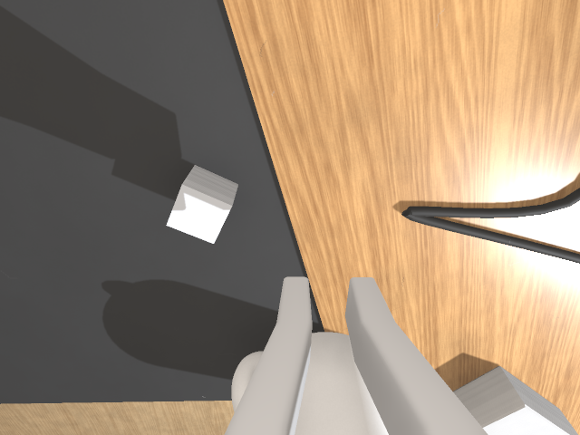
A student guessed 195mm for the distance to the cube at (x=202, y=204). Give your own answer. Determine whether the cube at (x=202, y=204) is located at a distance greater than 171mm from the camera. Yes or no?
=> No.
